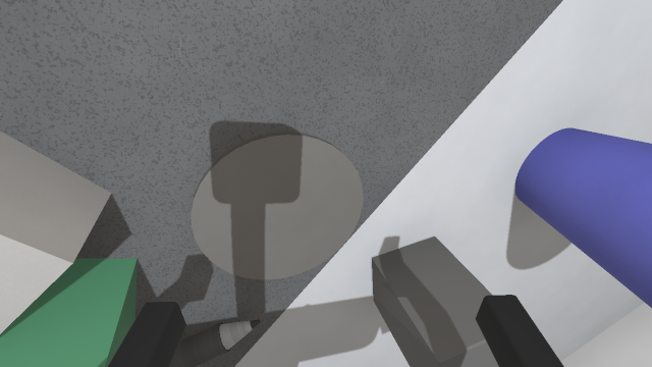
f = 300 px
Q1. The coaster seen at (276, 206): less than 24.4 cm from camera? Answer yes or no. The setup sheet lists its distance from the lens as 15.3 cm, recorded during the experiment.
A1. Yes

